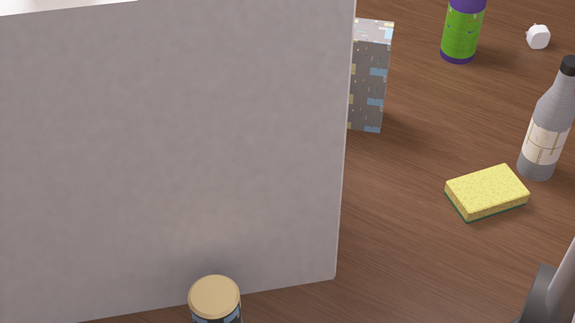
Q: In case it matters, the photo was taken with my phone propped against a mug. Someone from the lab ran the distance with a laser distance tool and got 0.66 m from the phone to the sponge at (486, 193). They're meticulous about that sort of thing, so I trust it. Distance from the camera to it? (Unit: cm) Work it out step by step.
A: Distance = 66.0 cm, as given
So the depth is 66.0 cm.
